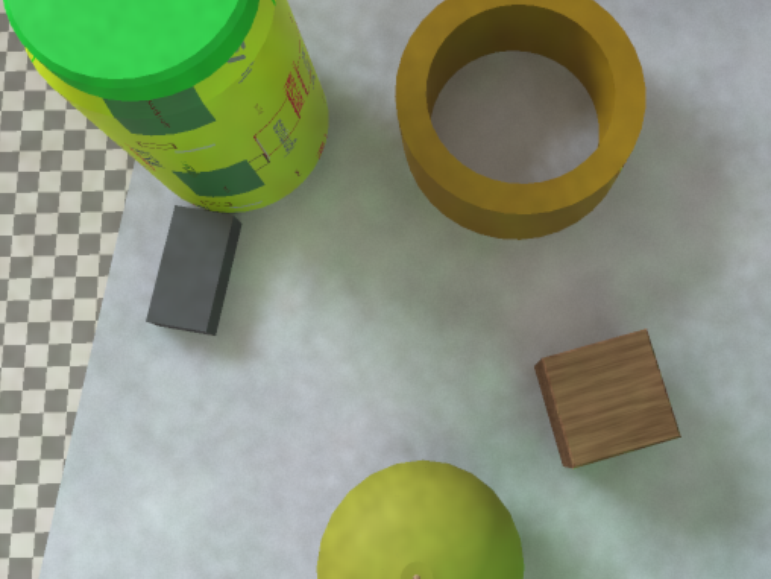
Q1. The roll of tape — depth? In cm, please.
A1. It's roughly 42.1cm from the lens.

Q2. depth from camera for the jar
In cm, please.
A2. 28.3cm, roughly.

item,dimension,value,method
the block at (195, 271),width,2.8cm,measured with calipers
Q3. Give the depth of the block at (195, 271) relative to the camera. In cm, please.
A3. The camera is 39.9cm from the block at (195, 271).

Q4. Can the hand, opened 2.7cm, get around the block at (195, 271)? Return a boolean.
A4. false

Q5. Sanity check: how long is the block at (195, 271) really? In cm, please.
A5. It's 5cm long.

